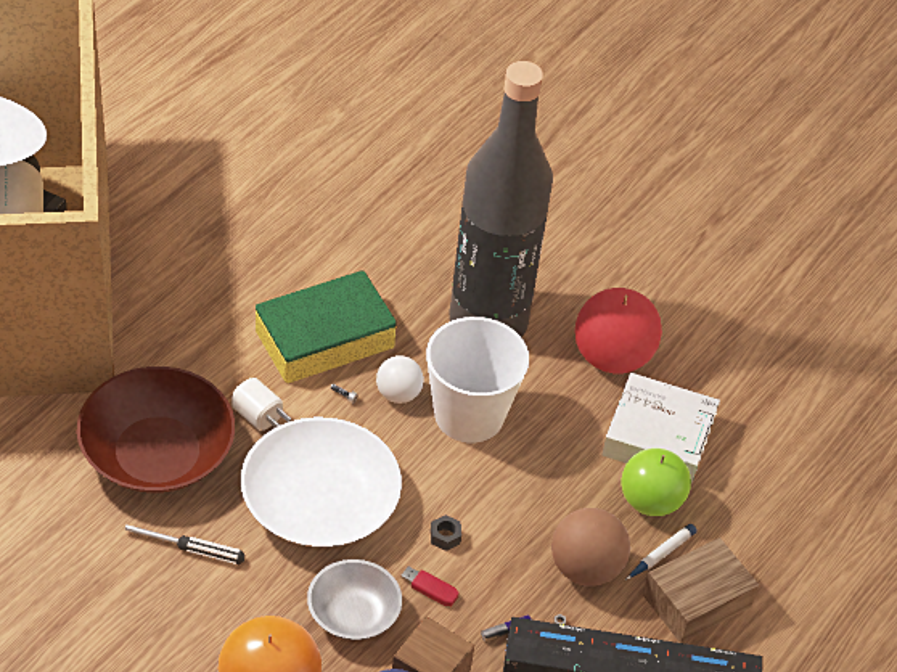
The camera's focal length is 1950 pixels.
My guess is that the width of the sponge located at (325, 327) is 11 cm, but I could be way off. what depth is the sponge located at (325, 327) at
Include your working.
Real size ~ 7.9 cm
Edges: (313, 287), (339, 365)
Size in pixels = sqrt((339 - 313)**2 + (365 - 287)**2) = 82 px
Distance from the camera = focal length * real size / size in pixels = 1950 * 7.9 / 82 = 187.9 cm
